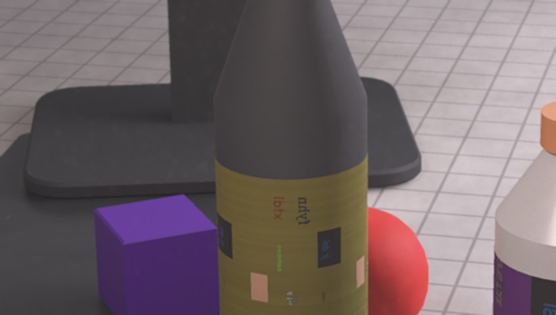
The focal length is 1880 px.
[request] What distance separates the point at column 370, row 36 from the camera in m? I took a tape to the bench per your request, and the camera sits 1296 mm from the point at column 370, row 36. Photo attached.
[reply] 1.296 meters.
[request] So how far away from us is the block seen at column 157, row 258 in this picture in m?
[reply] 0.849 meters.
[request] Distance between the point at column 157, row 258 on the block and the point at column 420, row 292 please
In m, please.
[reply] 0.121 meters.
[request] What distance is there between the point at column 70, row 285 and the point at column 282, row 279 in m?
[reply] 0.206 meters.
